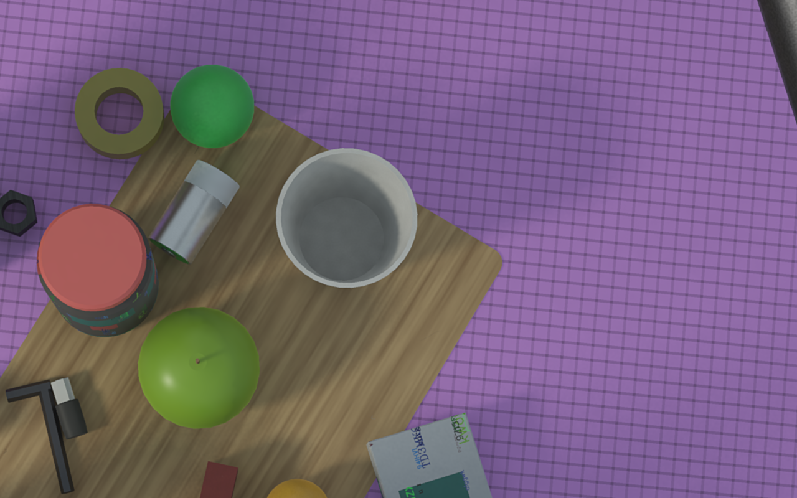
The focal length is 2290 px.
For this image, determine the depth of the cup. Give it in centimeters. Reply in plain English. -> It's roughly 151 centimeters from the lens.
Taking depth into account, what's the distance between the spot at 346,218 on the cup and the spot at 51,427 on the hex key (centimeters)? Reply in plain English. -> I get 24 centimeters.
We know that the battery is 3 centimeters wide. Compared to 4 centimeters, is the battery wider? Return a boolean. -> false
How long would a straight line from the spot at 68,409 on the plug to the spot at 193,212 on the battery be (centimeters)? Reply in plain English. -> Straight line: 14 centimeters.
